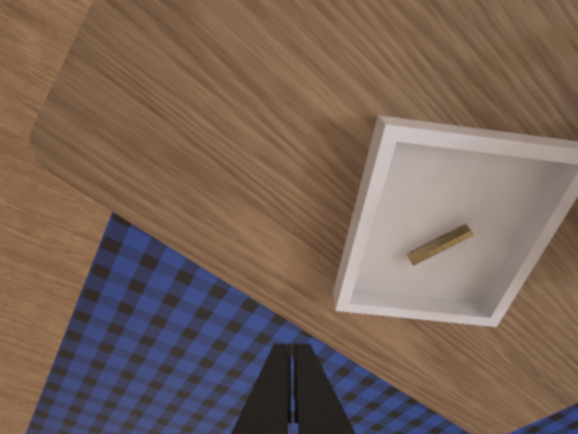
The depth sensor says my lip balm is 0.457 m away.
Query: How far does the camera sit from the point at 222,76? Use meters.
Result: 0.156 m
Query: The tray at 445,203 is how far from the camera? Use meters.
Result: 0.184 m
